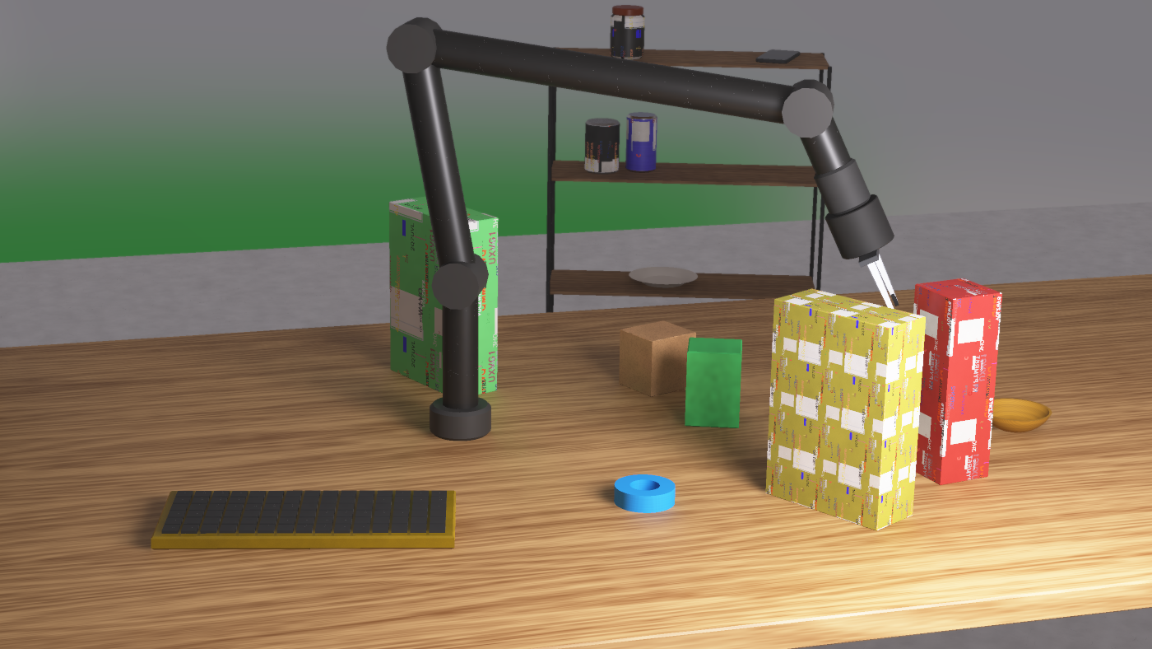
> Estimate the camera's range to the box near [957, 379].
2.19 meters
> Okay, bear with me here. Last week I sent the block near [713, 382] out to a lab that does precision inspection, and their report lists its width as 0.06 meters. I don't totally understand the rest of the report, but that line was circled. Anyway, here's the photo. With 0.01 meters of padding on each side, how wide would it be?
0.08 meters
